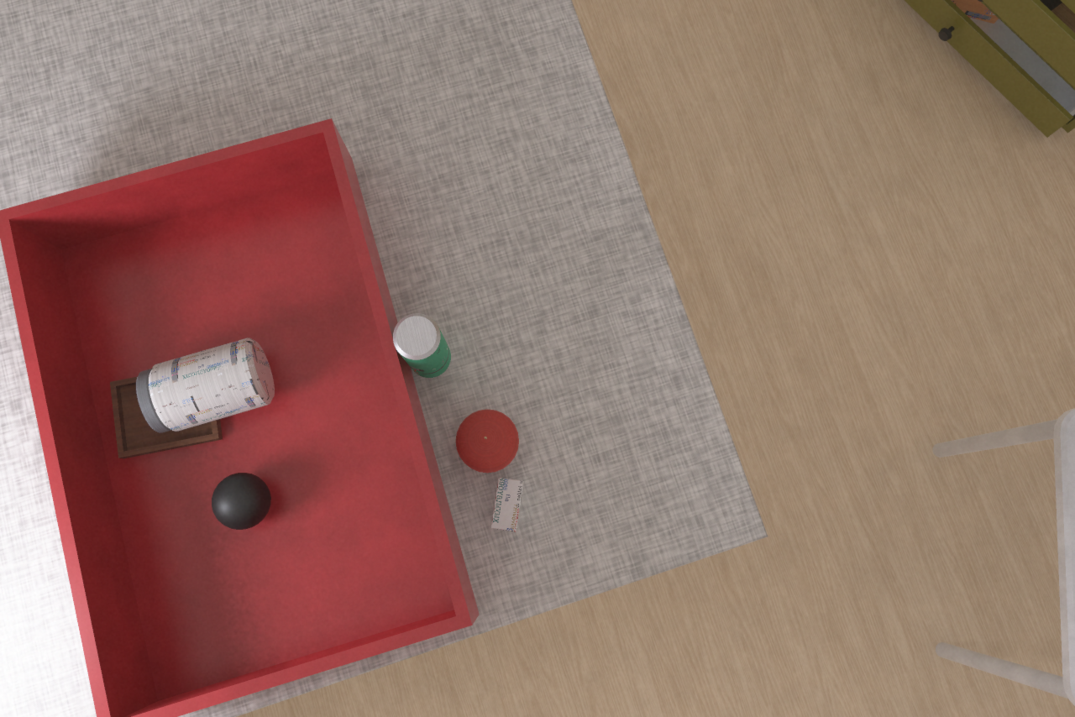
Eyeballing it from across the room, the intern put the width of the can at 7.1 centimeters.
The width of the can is 4.9 centimeters.
